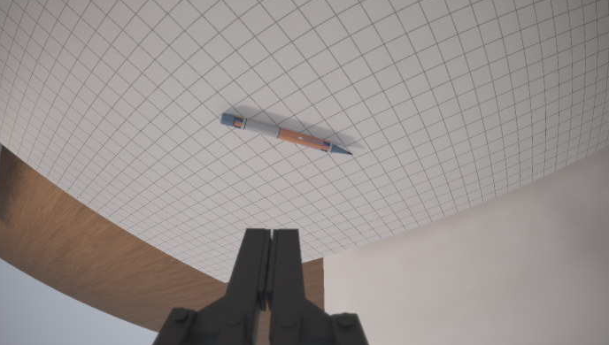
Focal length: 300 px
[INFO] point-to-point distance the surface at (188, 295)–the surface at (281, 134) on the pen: 258.3 cm
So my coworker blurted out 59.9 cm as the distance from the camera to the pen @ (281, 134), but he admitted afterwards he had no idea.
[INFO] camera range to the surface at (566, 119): 19.3 cm
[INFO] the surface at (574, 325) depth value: 33 cm
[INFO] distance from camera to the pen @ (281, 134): 20.8 cm
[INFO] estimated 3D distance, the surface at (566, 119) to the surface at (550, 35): 9.2 cm
